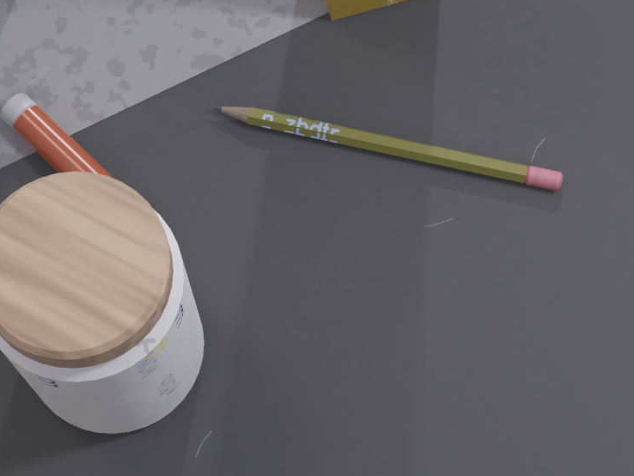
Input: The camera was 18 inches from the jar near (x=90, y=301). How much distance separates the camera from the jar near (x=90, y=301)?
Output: 18 inches
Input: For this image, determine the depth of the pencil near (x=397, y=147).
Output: approximately 23 inches
